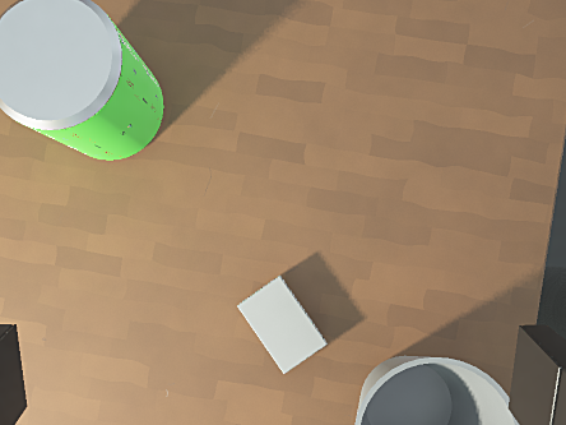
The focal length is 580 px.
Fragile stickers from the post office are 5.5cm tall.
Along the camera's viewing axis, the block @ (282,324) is 37.4cm out.
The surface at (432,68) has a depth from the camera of 40.4cm.
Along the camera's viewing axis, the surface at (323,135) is 40.1cm out.
